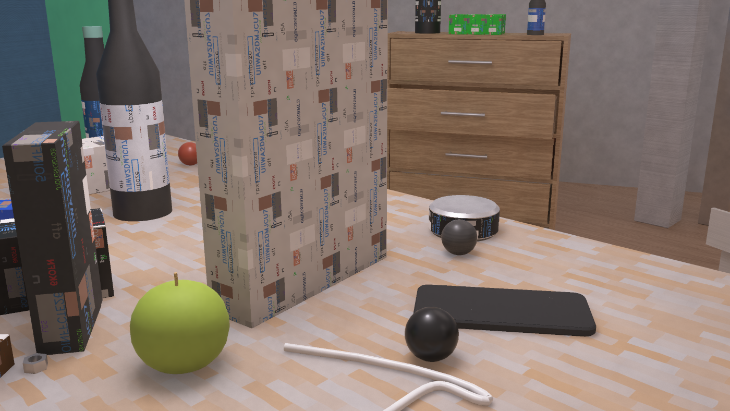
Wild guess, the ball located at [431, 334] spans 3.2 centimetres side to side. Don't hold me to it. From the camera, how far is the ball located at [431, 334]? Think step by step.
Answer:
True size ≈ 4.1 cm
Opposite edges: (412, 315), (450, 353)
Size in pixels = √((450 - 412)² + (353 - 315)²) = 54 px
Focal length ≈ 680 px
Distance = focal length × true size / size in pixels = 680 × 4.1 / 54 = 51.6 cm
